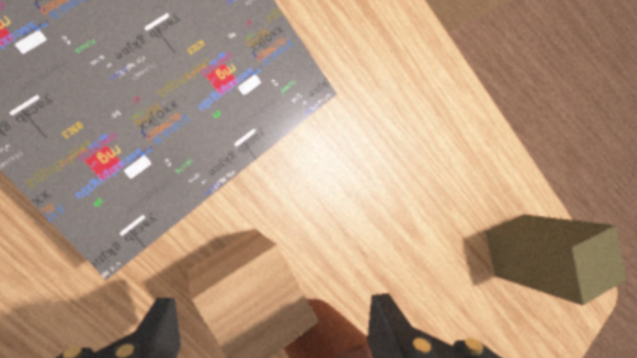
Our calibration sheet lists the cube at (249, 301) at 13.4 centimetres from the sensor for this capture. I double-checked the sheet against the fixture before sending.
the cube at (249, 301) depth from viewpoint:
13.4 centimetres.
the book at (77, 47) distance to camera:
11.1 centimetres.
